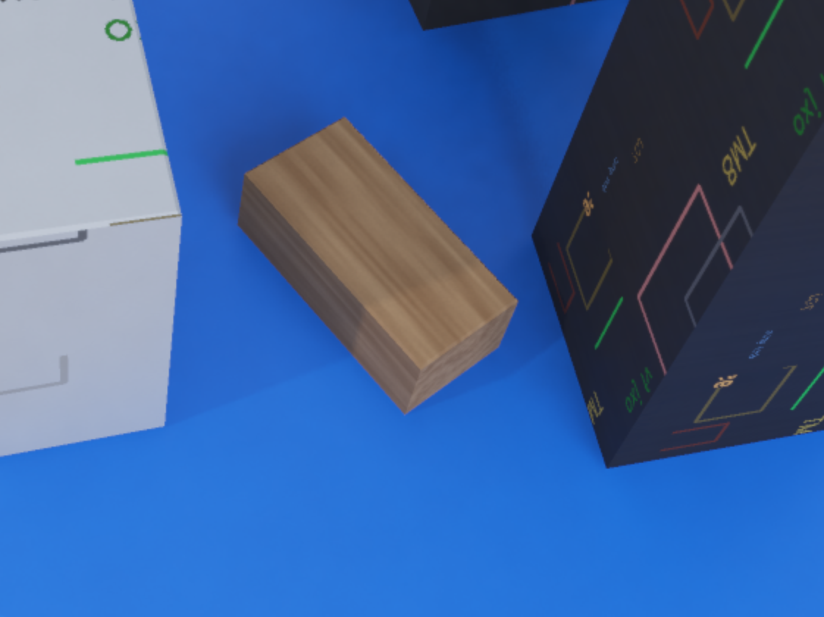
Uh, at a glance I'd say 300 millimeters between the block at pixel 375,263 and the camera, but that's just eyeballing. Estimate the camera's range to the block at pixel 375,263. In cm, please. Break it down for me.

True size ~ 3.8 cm
Endpoints: (313, 311), (430, 208)
Apparent size = sqrt((430 - 313)**2 + (311 - 208)**2) = 156 px
Focal length ~ 1540 px
Depth = focal length * true size / apparent size = 1540 * 3.8 / 156 = 37.5 cm
